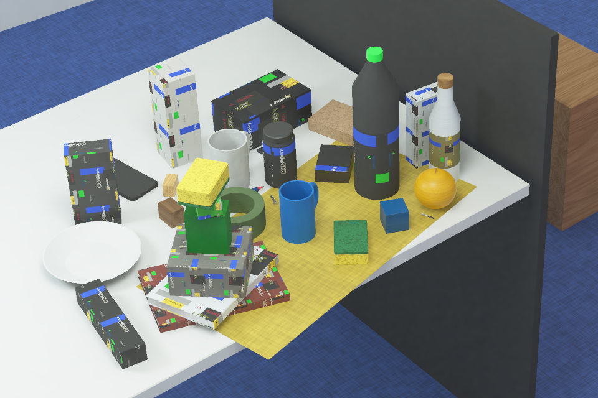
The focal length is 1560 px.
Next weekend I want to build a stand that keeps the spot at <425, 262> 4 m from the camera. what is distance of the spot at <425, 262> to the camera Around 3.52 m.
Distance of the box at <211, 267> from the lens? Around 2.72 m.
